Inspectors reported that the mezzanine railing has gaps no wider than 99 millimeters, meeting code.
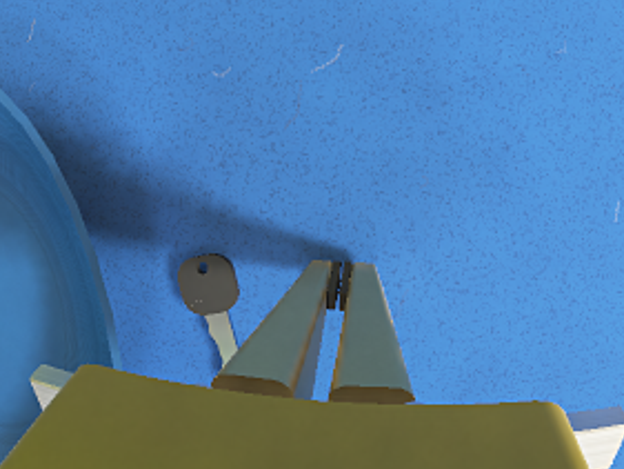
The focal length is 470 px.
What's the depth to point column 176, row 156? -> Around 150 millimeters.
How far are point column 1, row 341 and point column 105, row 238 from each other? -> About 68 millimeters.
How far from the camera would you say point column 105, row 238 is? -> Maybe 155 millimeters.
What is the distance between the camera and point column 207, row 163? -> Its depth is about 149 millimeters.
